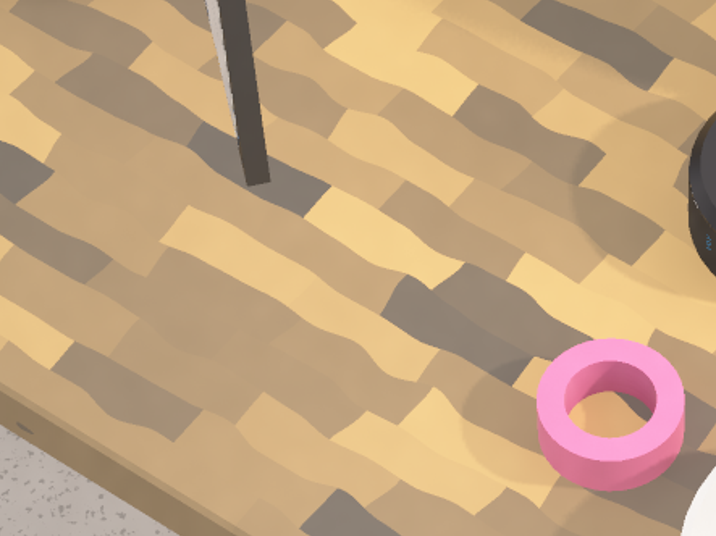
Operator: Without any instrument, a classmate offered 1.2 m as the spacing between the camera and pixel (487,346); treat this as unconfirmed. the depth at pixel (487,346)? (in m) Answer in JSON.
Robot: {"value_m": 1.27}
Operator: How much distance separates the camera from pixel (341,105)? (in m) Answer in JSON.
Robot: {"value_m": 1.34}
